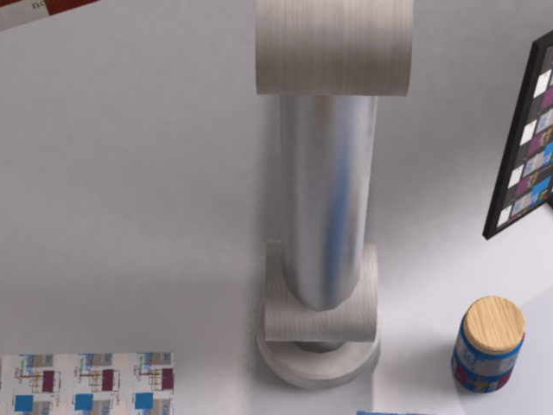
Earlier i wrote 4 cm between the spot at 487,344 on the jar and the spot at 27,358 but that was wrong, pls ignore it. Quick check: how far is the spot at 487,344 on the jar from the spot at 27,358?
47 cm
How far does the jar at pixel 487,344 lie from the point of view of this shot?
127 cm
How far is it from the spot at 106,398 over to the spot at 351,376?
25 cm
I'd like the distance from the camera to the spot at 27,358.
137 cm
